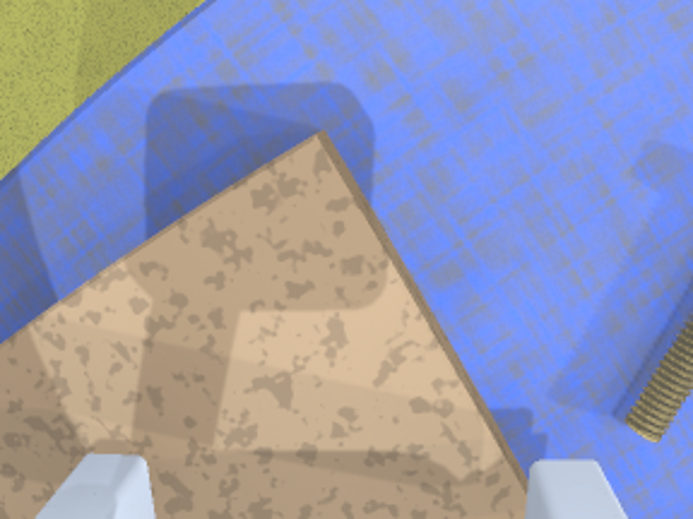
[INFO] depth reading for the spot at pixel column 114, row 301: 127 mm
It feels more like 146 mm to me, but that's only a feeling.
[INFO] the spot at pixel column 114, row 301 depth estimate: 127 mm
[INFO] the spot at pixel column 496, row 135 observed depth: 143 mm
